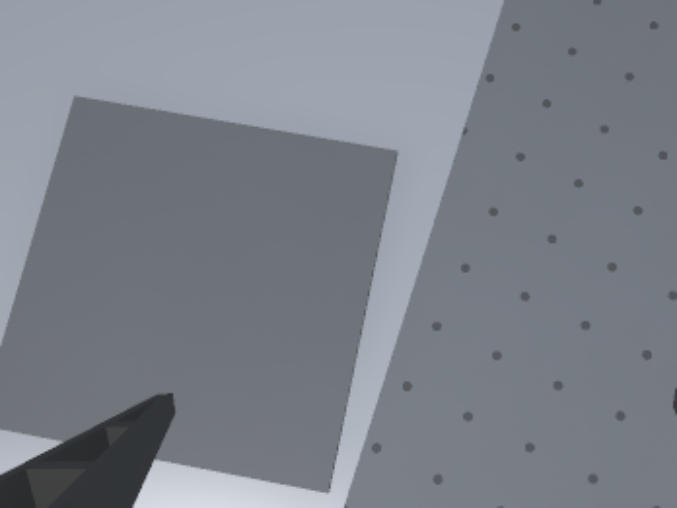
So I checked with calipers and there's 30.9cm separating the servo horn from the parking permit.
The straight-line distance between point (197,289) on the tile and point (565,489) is 10.1cm.
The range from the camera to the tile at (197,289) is 17.7cm.
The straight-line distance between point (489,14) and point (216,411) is 12.4cm.
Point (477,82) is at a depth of 18.3cm.
